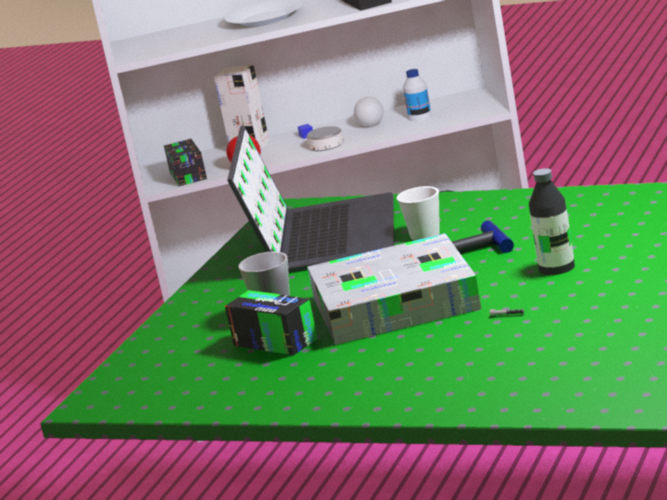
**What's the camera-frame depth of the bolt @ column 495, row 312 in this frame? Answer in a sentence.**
The scene depth at the bolt @ column 495, row 312 is 2.99 m.

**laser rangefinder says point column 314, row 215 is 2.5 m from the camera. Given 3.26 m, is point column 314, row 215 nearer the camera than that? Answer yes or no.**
Yes

